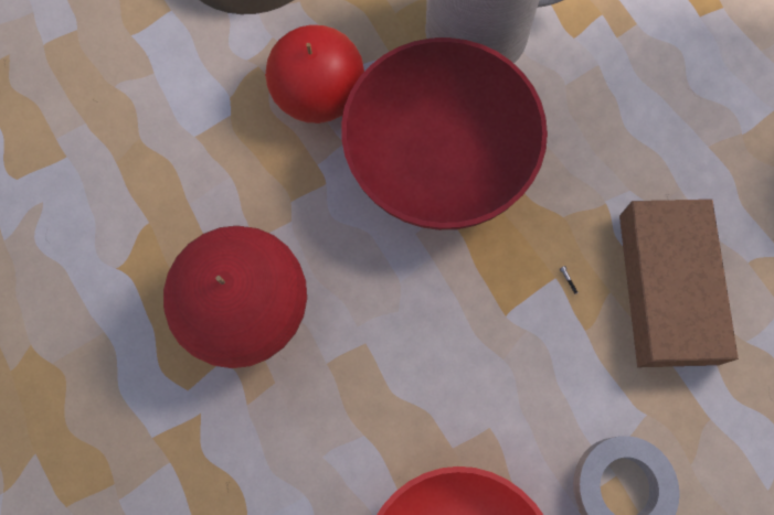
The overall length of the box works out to 0.096 metres.
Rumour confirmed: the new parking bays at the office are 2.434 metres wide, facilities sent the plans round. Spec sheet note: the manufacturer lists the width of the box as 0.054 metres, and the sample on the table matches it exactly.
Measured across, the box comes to 0.054 metres.
